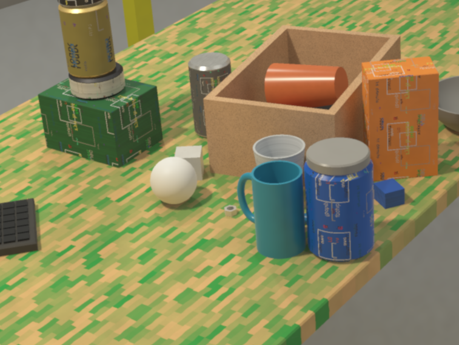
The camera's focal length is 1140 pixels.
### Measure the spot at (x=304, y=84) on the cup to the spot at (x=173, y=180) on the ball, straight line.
0.25 m

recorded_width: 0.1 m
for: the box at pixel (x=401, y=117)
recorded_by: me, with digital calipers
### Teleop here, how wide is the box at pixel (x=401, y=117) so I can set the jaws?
0.1 m, going by the figure you gave.

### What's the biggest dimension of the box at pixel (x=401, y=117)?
0.16 m end to end.

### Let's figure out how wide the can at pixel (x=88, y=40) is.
0.07 m

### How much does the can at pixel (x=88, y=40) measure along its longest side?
0.11 m.

